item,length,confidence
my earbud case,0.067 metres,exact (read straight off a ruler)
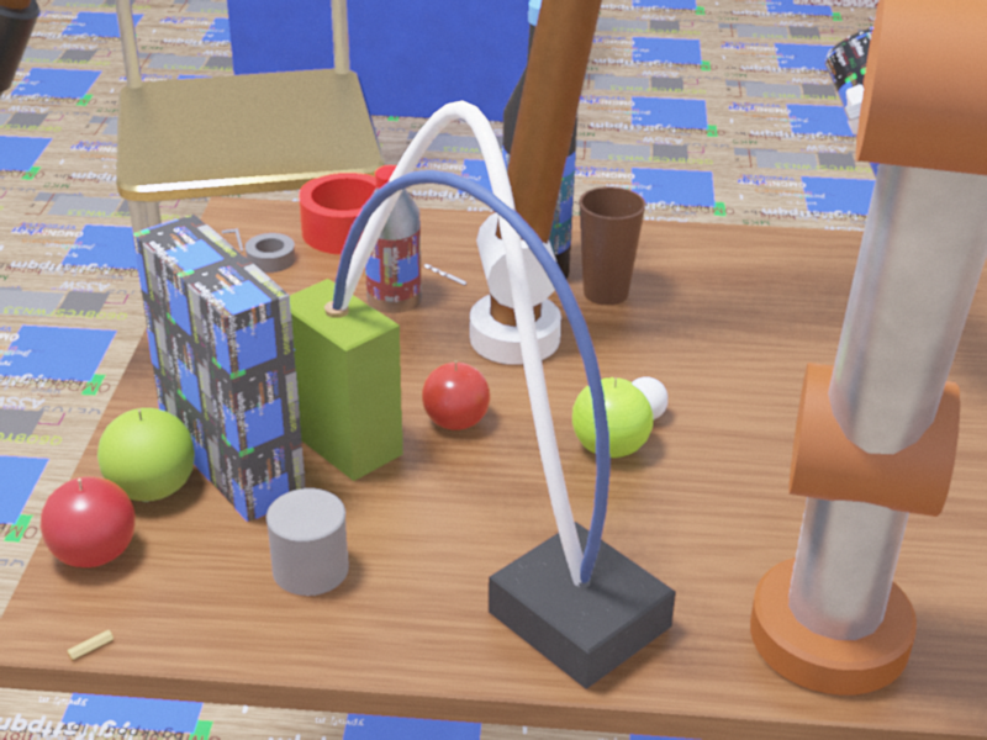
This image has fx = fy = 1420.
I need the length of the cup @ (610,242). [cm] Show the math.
Depth ~ 148.1 cm
Edges: (612, 186), (612, 305)
Size in the image = 305 - 186 = 119 px
True size = depth * size in the image / focal length = 148.1 * 119 / 1420 = 12.4 cm
